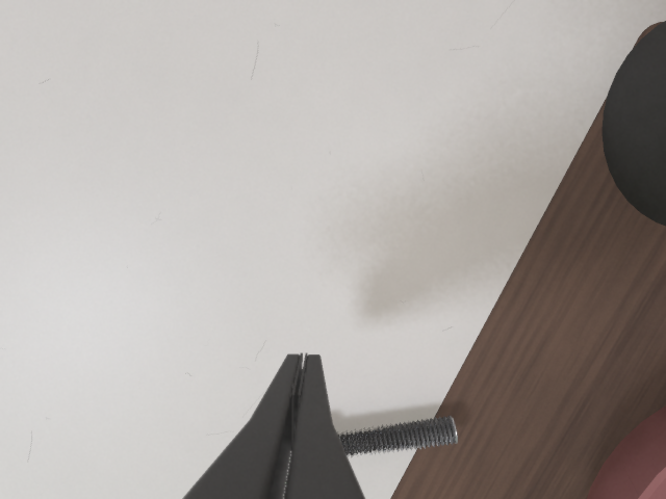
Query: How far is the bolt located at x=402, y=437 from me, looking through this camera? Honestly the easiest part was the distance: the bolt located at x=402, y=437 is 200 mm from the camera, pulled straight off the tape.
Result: Using the given value, 200 mm.
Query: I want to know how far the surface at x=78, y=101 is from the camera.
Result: 190 mm from the camera.
